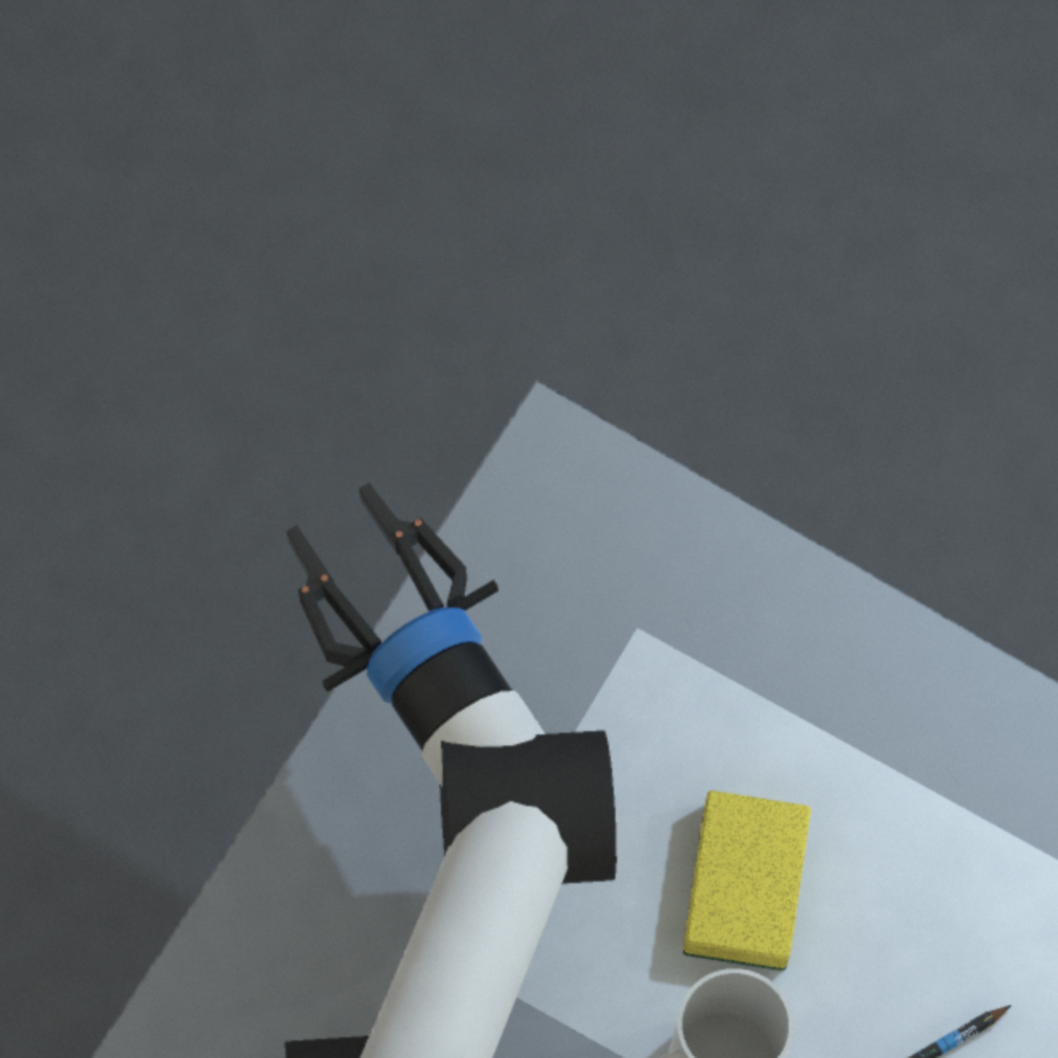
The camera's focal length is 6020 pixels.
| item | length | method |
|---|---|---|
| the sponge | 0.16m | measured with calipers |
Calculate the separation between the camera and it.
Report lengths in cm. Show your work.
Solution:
Actual span = 16.0 cm (given)
Opposite edges: (734, 962), (759, 798)
Span in the image = √((759 - 734)² + (962 - 798)²) = 166 px
Distance = focal length · actual span / span in the image = 6020 · 16.0 / 166 = 580.2 cm
